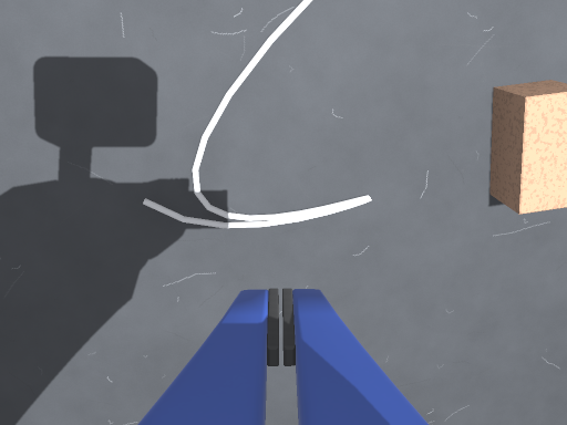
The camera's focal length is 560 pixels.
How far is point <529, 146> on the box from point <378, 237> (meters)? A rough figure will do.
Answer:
0.12 m
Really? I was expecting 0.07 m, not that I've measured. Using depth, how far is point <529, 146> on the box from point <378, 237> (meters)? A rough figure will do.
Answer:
0.12 m
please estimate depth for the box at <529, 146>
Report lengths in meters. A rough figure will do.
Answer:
0.37 m
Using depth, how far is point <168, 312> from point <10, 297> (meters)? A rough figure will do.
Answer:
0.11 m
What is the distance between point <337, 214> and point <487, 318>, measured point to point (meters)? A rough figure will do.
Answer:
0.16 m
